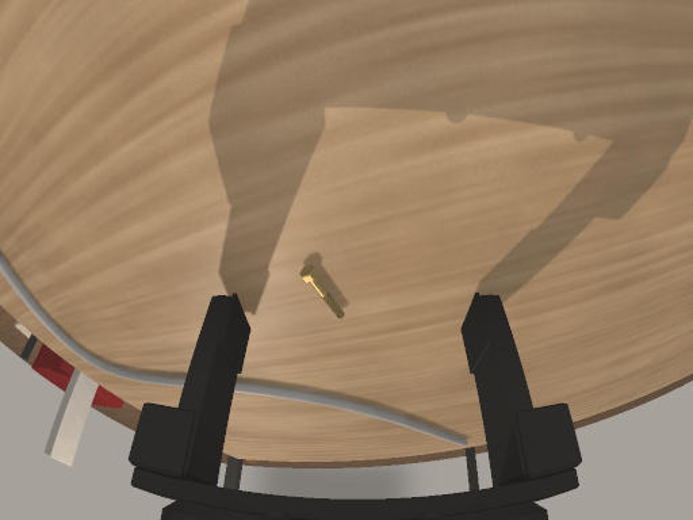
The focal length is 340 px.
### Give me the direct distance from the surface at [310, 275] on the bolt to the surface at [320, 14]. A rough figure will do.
0.07 metres.

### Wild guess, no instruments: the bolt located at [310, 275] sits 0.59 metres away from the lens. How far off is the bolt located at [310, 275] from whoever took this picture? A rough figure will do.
0.1 metres.

